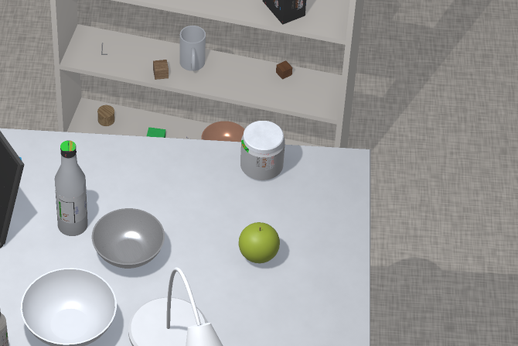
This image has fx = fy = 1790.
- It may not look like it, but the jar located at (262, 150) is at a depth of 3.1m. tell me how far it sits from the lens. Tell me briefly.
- 3.1m from the camera.
